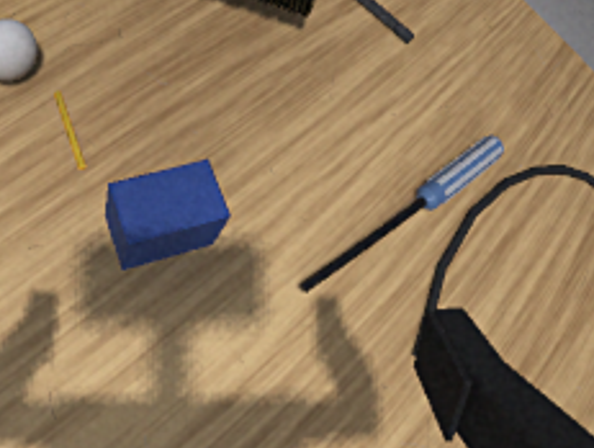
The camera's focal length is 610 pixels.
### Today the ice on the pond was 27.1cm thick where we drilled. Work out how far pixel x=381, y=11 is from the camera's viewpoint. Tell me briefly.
That's 33.2cm.

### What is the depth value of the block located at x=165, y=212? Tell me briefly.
21.8cm from the camera.

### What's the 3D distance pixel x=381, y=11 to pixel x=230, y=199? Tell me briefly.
That's roughly 14.9cm.

